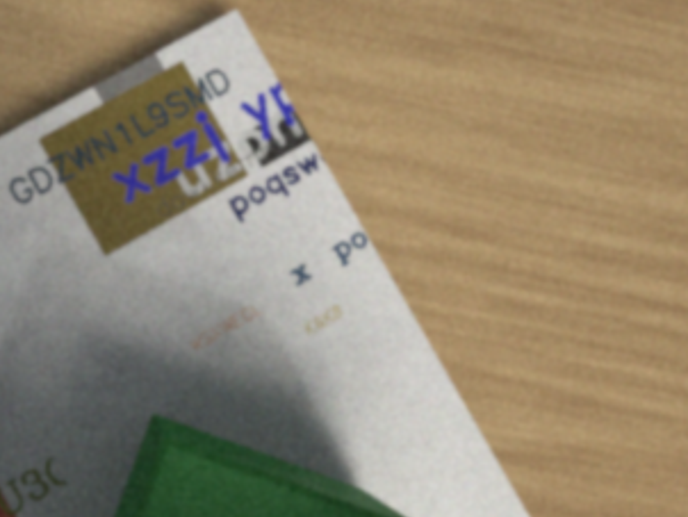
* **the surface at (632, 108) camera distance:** 24.2 centimeters
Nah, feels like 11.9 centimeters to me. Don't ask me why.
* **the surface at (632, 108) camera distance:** 24.2 centimeters
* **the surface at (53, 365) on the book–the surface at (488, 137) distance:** 10.9 centimeters
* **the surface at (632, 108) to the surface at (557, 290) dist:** 4.6 centimeters
